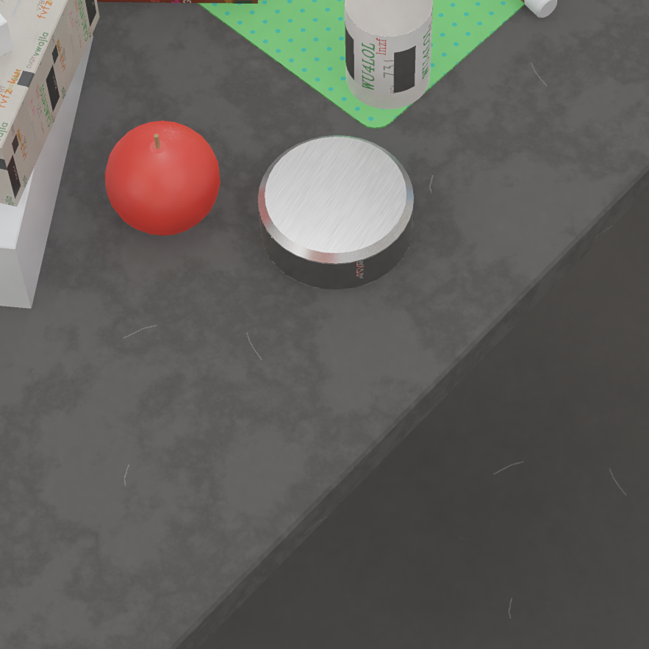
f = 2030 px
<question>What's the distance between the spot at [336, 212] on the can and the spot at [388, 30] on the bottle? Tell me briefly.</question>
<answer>I'd say 10.6 cm.</answer>
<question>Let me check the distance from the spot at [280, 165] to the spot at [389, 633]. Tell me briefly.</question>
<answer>Approximately 77.7 cm.</answer>
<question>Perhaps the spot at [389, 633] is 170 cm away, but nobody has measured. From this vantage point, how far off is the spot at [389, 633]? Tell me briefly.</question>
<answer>Around 179.8 cm.</answer>
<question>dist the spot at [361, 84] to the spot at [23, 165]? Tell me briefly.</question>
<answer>21.1 cm or so.</answer>
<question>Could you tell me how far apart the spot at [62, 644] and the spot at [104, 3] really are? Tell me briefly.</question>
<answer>It comes to 41.2 cm.</answer>
